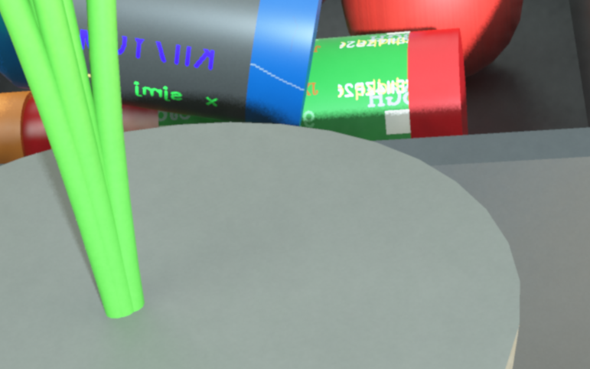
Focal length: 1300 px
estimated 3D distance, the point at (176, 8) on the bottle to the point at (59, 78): 17 cm
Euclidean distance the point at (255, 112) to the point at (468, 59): 12.1 cm
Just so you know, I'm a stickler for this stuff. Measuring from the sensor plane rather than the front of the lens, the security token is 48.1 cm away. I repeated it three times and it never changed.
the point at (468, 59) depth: 45 cm
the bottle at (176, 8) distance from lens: 33.9 cm
